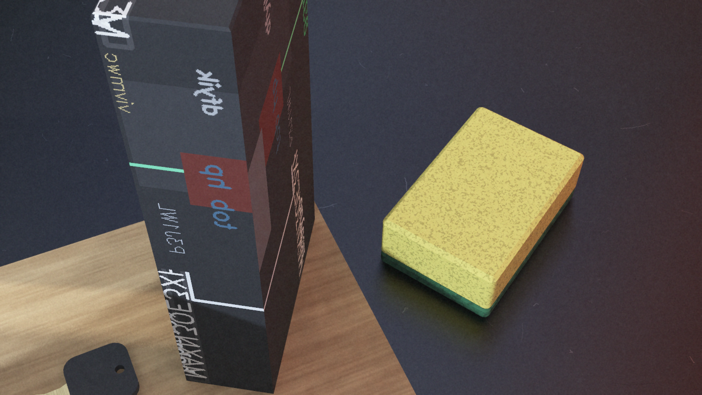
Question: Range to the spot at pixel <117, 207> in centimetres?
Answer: About 45.9 centimeters

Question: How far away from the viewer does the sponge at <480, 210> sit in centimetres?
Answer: About 42.1 centimeters

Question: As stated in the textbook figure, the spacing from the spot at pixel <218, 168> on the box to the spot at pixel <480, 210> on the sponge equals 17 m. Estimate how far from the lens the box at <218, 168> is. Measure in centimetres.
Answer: About 28.7 centimeters

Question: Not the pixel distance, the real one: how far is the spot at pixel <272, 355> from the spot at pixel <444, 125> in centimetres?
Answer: About 17.1 centimeters

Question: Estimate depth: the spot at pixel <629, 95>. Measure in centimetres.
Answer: About 50.9 centimeters

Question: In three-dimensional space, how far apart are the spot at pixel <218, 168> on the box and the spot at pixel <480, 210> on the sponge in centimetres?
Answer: Roughly 16.6 centimeters. The 17 m figure must have the wrong number or unit.

